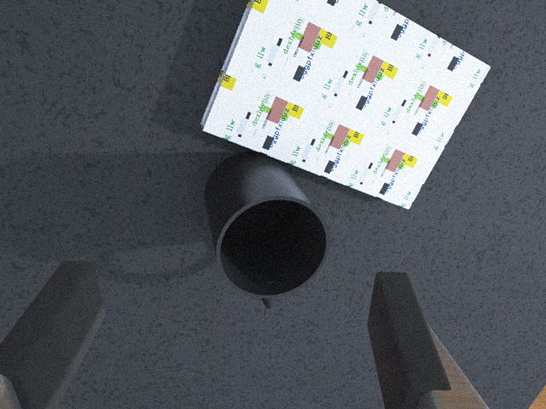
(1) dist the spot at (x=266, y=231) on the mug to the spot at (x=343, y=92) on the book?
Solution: I get 6 inches.
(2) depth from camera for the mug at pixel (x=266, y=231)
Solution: 17 inches or so.
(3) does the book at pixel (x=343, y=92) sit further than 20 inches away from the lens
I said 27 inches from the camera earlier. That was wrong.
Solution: no
